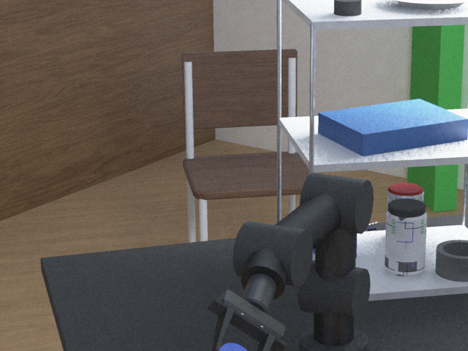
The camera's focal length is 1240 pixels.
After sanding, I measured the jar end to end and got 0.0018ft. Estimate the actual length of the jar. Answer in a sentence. It looks closer to 0.5ft, so I'd double-check that 0.0018ft.
